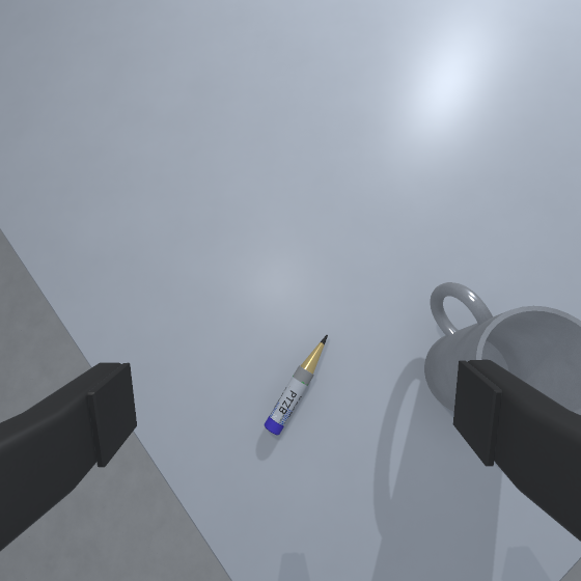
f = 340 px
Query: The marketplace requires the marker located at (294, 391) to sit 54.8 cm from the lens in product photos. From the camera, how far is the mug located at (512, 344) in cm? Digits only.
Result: 27
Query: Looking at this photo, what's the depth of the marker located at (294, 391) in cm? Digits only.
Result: 29.5
